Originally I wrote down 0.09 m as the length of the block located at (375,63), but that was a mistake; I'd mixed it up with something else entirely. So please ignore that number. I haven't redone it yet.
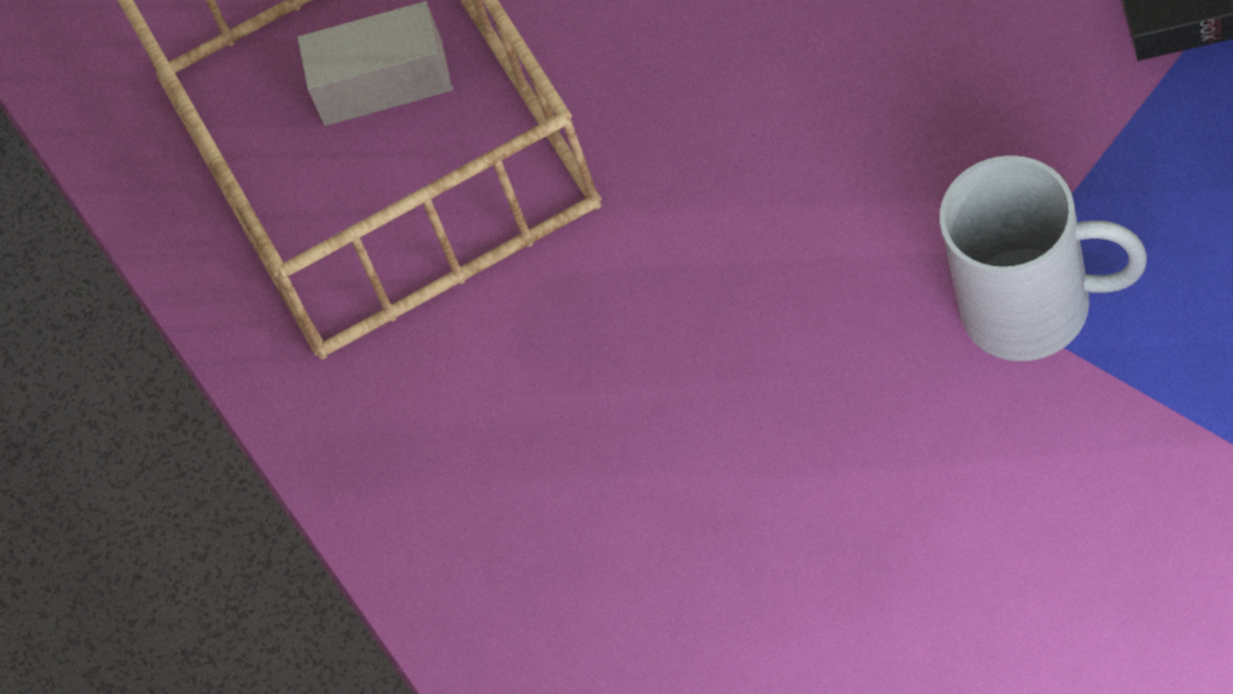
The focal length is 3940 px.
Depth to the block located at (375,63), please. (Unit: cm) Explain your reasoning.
True size ≈ 8.5 cm
Endpoints: (306, 82), (442, 45)
Size in the image = √((442 − 306)² + (82 − 45)²) = 141 px
Distance from the camera = focal length × true size / size in the image = 3940 × 8.5 / 141 = 237.5 cm
